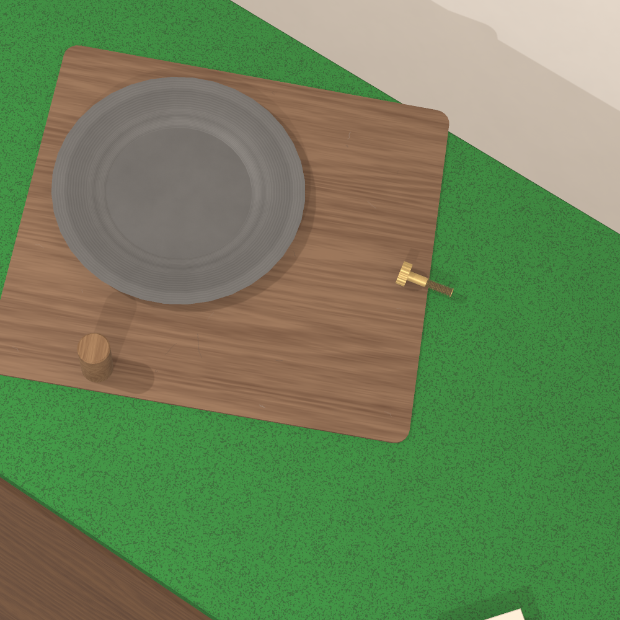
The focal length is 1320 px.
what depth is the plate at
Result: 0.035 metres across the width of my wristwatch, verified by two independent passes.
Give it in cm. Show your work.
Actual size ≈ 25.4 cm
Edge pixels: (51, 190), (304, 190)
Apparent size = 304 - 51 = 253 px
Distance = focal length × actual size / apparent size = 1320 × 25.4 / 253 = 132.5 cm
